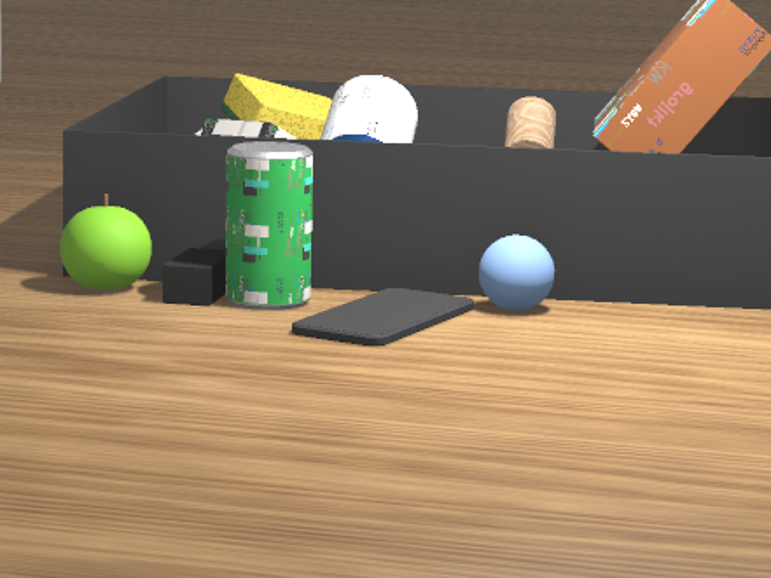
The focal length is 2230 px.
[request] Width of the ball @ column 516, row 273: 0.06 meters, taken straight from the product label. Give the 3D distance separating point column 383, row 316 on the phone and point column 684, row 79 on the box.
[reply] Roughly 0.41 meters
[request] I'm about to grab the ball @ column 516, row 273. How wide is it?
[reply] 0.06 meters
